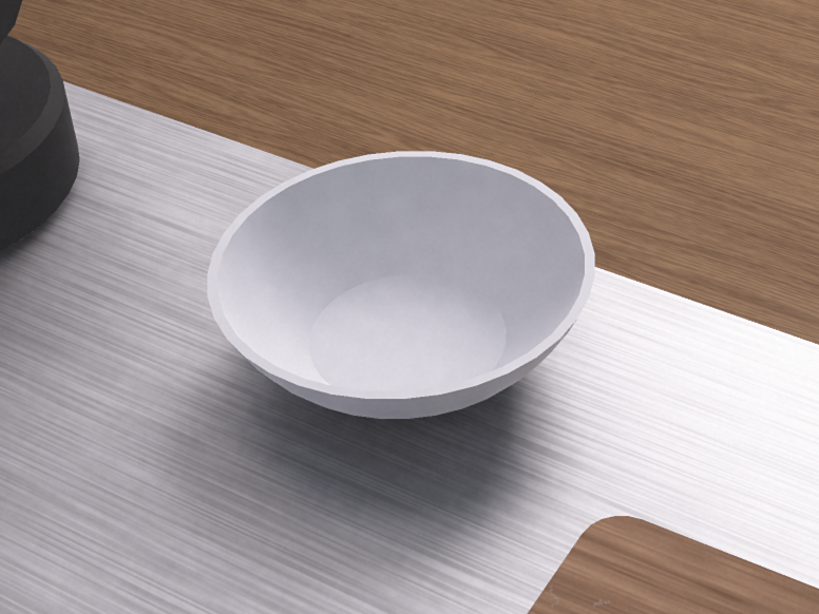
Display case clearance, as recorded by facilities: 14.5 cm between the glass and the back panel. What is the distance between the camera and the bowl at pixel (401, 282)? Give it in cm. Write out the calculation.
True size ~ 11.1 cm
Opposite edges: (207, 284), (591, 284)
Apparent size = 591 - 207 = 384 px
Focal length ~ 1680 px
Distance from the camera = focal length * true size / apparent size = 1680 * 11.1 / 384 = 48.6 cm
